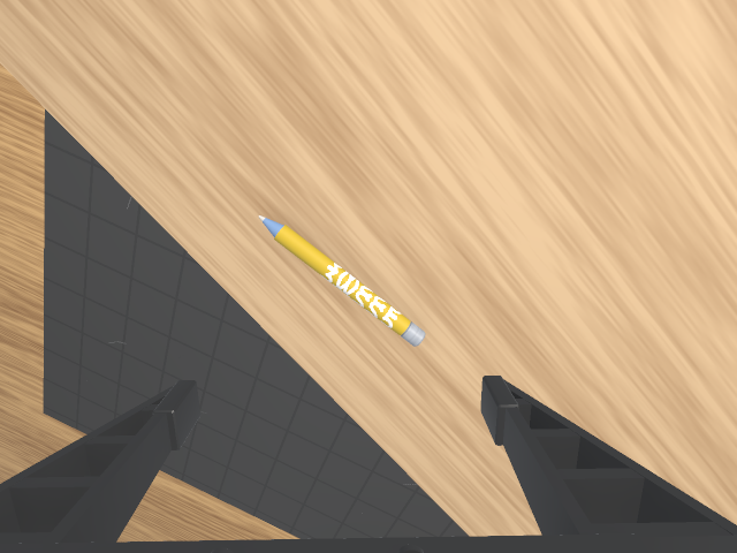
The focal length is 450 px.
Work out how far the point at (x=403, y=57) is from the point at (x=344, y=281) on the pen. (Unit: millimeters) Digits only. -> 120
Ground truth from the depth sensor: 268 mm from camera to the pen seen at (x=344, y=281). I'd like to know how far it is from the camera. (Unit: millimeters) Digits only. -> 268
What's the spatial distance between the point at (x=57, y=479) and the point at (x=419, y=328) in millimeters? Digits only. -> 198
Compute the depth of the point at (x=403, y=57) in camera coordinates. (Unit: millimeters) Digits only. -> 220
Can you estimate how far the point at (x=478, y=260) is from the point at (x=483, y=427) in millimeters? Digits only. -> 121
